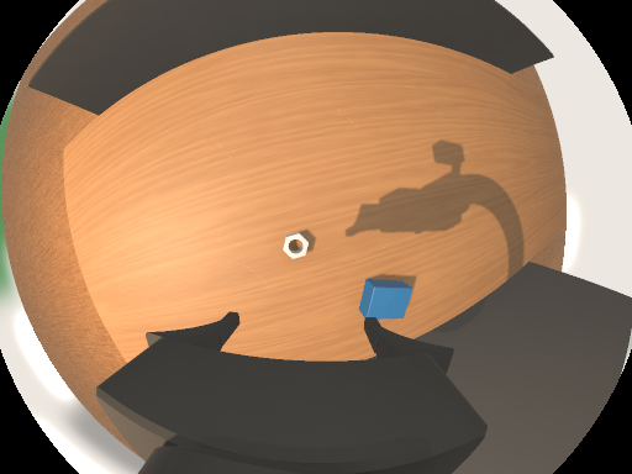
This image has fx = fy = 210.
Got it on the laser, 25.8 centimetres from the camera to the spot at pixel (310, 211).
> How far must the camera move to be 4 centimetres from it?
21.8 centimetres
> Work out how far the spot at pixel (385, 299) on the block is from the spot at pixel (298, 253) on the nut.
About 13.1 centimetres
